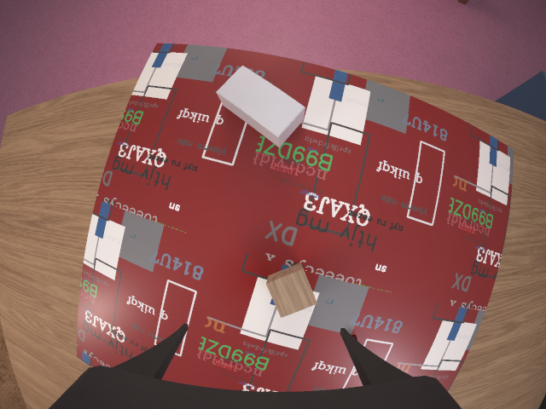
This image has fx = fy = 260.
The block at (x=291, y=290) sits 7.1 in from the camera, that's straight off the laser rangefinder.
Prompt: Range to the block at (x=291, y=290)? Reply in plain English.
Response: It's 7.1 in.

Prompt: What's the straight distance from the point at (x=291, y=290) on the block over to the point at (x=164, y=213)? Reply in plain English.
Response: 5.1 in

